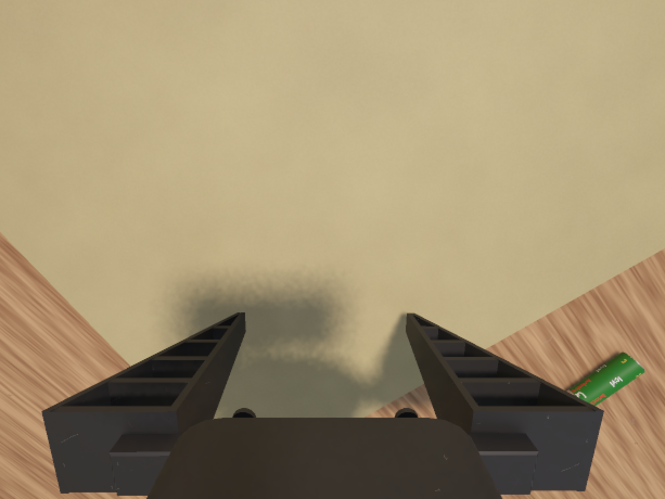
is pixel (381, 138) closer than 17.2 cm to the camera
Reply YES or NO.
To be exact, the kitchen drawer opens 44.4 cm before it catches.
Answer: YES
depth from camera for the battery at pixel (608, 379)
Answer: 15.5 cm
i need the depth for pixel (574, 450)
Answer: 8.4 cm
